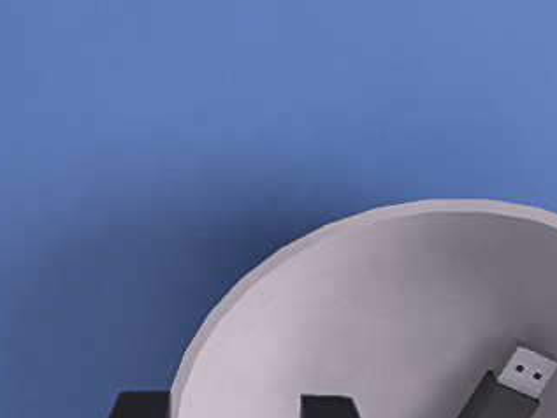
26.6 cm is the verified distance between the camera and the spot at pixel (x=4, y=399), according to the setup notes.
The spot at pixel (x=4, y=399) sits 26.6 cm from the camera.
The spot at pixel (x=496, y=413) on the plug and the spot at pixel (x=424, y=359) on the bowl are 2.3 cm apart.
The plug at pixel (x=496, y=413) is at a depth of 25.6 cm.
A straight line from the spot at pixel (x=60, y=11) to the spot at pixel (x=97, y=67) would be 1.7 cm long.
